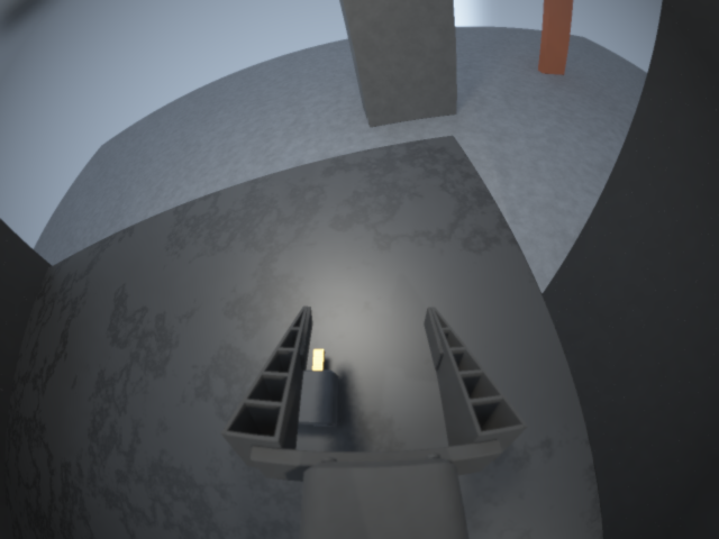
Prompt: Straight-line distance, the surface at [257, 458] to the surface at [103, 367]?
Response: 277 millimetres

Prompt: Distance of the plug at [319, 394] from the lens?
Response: 164 millimetres

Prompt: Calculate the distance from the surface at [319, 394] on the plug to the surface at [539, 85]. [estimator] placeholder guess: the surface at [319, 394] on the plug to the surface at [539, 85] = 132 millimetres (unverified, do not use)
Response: 2711 millimetres

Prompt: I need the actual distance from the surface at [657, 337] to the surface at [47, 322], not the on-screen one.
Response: 1012 millimetres

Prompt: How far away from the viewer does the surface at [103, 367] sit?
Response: 219 millimetres

